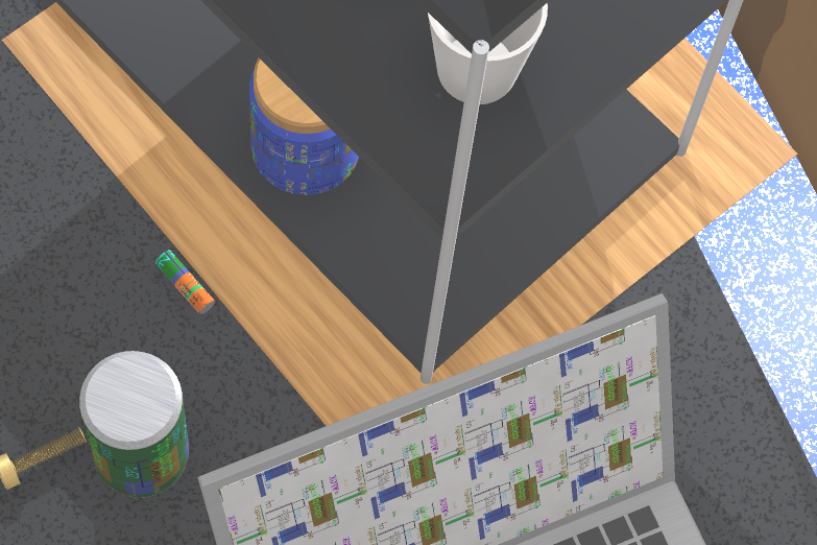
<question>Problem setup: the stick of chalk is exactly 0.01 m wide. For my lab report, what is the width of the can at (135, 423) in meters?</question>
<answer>0.06 m</answer>
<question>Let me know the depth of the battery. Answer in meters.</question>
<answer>1.7 m</answer>
